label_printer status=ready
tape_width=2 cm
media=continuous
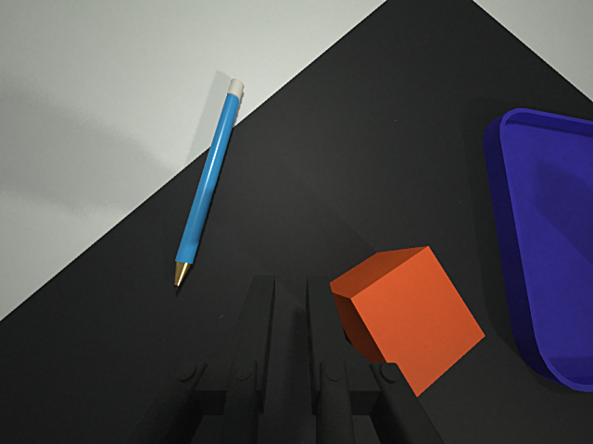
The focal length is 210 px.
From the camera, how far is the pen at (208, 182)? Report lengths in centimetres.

around 12.3 cm

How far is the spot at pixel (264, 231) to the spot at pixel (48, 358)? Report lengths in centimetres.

around 11.9 cm

